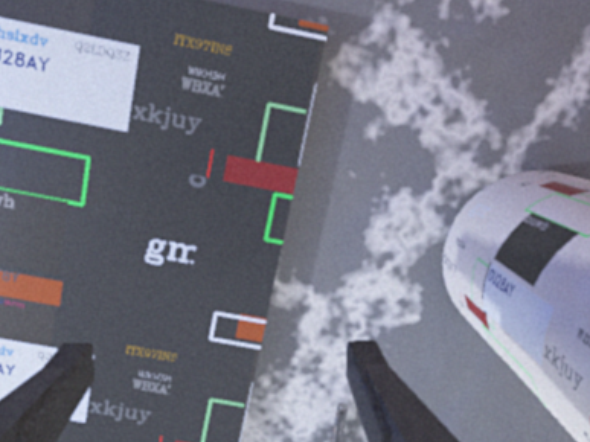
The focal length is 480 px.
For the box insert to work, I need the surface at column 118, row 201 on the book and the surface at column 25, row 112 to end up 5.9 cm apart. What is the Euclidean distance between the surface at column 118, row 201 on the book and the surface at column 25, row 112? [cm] From the surface at column 118, row 201 on the book to the surface at column 25, row 112 it is 4.9 cm.
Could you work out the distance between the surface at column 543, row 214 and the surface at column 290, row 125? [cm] Measured point to point, the surface at column 543, row 214 and the surface at column 290, row 125 are 9.2 cm apart.
